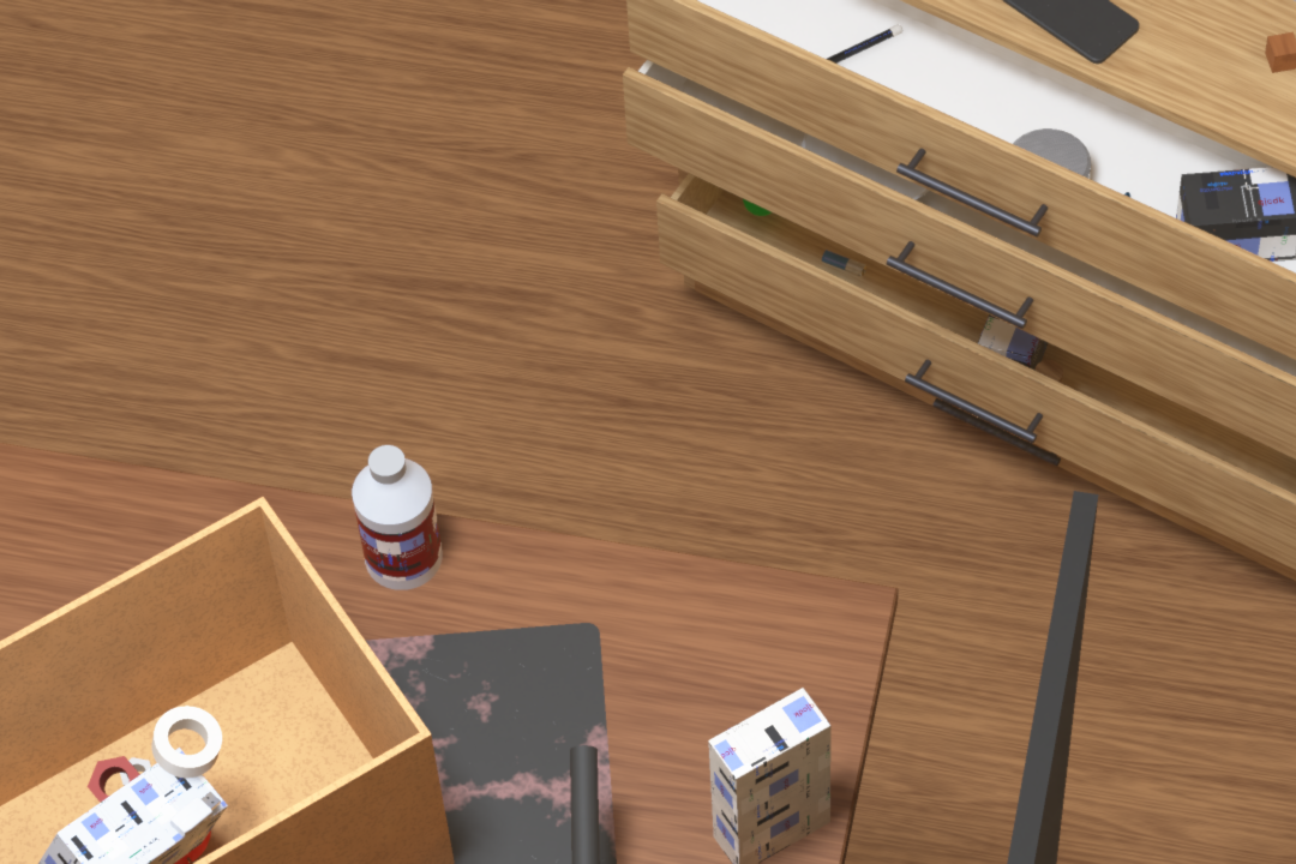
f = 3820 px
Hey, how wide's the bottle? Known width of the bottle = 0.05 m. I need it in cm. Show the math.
Real size = 5.0 cm (given)
Answer: 5.0 cm
